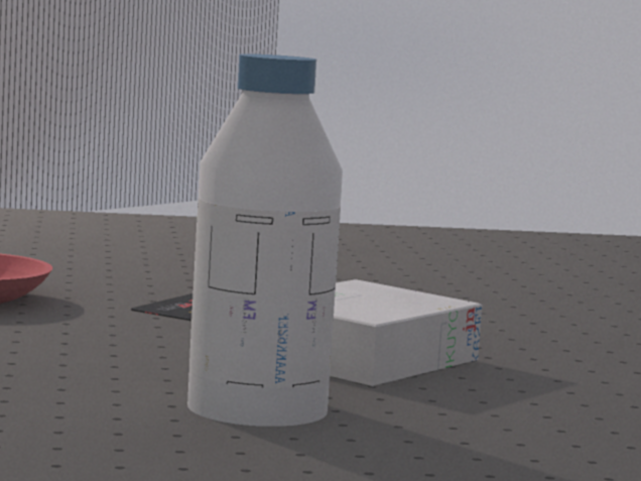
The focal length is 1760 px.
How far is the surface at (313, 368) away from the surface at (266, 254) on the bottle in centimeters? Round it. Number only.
5

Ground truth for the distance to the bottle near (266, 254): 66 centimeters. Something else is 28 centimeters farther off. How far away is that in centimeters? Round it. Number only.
94

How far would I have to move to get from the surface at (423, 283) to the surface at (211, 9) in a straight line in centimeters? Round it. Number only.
506

